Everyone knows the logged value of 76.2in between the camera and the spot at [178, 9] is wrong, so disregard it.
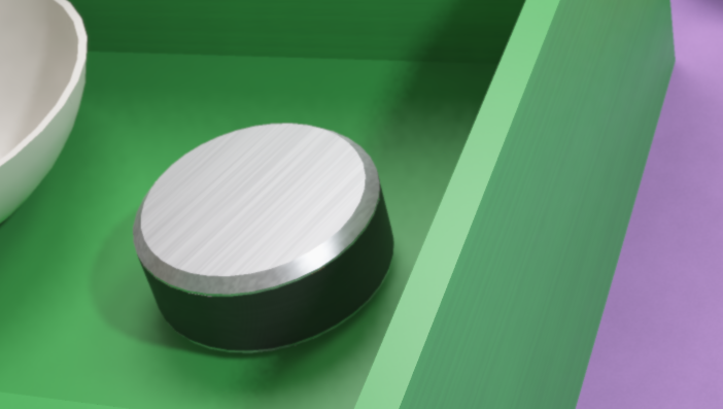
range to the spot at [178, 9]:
24.7in
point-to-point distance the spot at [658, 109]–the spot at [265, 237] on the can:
6.3in
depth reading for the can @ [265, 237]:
19.1in
